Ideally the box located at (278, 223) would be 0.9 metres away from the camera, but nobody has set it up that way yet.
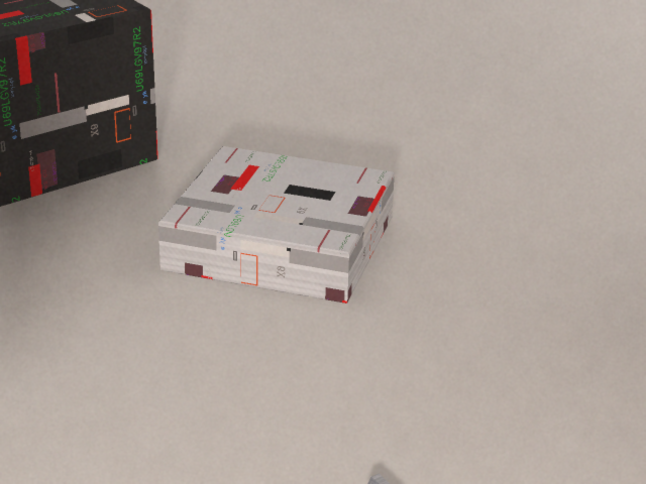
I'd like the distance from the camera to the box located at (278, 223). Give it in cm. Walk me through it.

True size ≈ 9.2 cm
Edge pixels: (173, 204), (380, 239)
Size in the image = sqrt((380 - 173)^2 + (239 - 204)^2) = 210 px
Focal length ≈ 1310 px
Distance = focal length * true size / size in the image = 1310 * 9.2 / 210 = 57.4 cm
